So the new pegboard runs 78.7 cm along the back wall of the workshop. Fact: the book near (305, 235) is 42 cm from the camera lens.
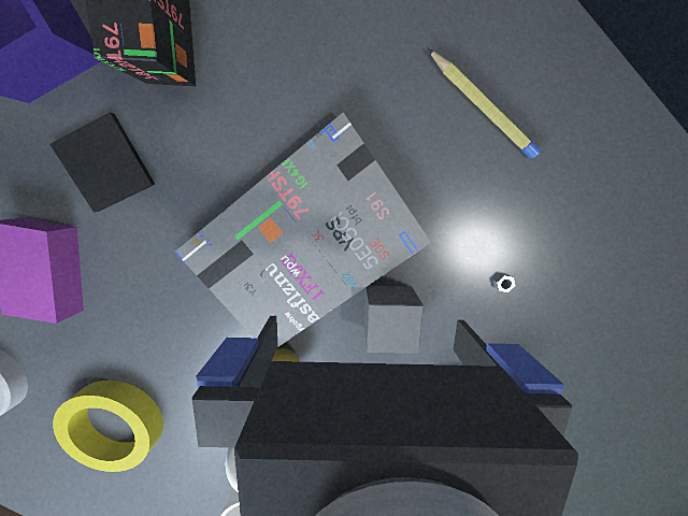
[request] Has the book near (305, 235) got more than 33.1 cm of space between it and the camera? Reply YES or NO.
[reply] YES
